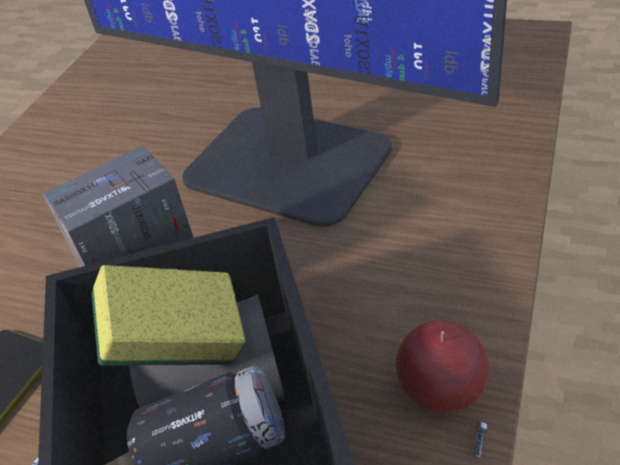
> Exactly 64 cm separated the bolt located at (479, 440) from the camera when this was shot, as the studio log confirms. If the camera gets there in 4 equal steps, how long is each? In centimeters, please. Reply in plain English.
That comes to 16 cm.
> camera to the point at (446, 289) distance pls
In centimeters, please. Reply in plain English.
78.3 cm from the camera.
